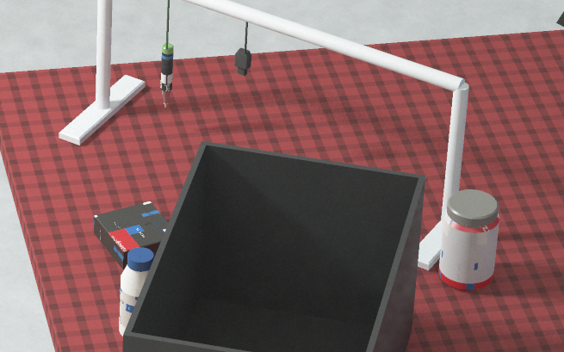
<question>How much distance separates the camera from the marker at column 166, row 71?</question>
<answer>13.9 ft</answer>
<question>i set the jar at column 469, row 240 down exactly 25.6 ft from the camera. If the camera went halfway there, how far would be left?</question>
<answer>12.8 ft</answer>
